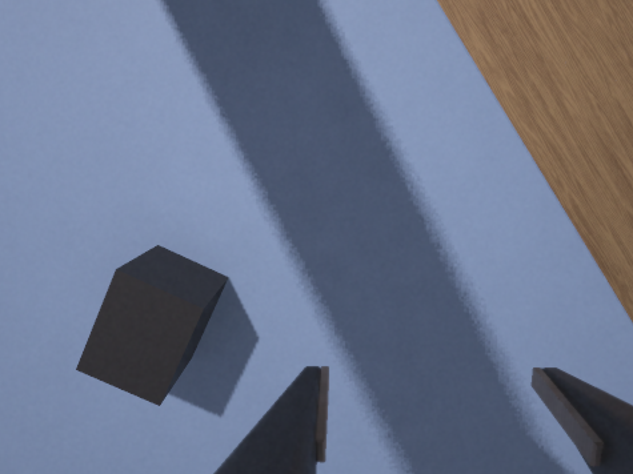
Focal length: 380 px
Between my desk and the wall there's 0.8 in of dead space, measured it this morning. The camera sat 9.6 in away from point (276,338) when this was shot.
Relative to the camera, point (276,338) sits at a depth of 9.6 in.
